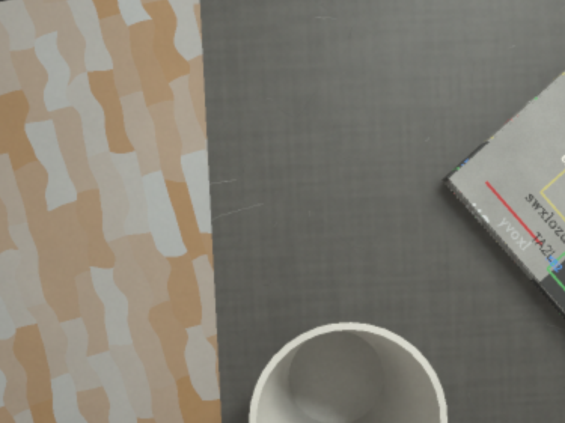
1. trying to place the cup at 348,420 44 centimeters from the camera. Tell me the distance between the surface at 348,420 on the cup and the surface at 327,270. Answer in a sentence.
The surface at 348,420 on the cup and the surface at 327,270 are 8.6 centimeters apart.
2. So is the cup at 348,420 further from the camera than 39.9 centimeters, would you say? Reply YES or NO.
NO
